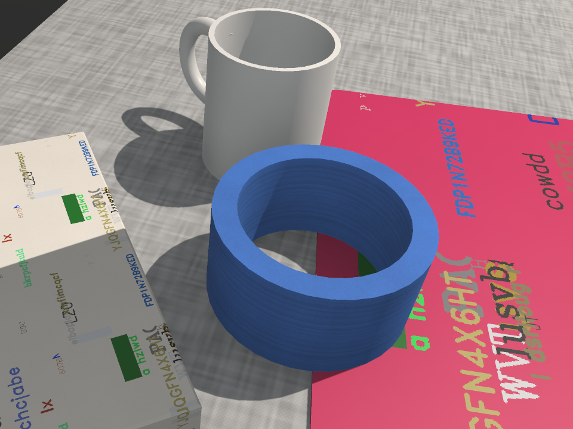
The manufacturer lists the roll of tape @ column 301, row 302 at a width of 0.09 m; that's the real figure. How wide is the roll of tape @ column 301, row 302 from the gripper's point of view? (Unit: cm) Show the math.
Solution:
Actual size: about 9.0 cm (given)
No estimate is needed, so the answer is 9.0 cm.
